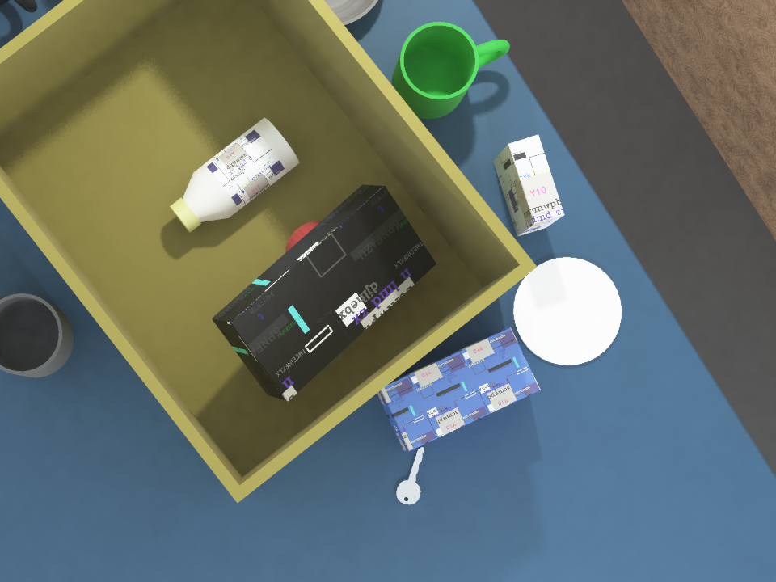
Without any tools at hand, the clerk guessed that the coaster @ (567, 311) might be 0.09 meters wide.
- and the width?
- About 0.1 meters.
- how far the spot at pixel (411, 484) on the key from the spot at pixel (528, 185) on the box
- Somewhere around 0.29 meters.
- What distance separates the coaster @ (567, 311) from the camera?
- 1.53 meters.
